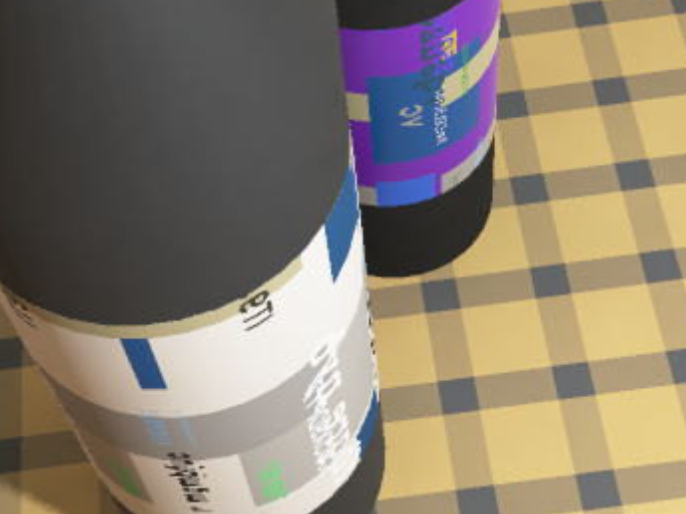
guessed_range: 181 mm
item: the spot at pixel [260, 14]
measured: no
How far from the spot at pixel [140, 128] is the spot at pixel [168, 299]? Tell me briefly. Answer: About 42 mm.
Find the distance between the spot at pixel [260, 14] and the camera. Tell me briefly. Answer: Roughly 212 mm.
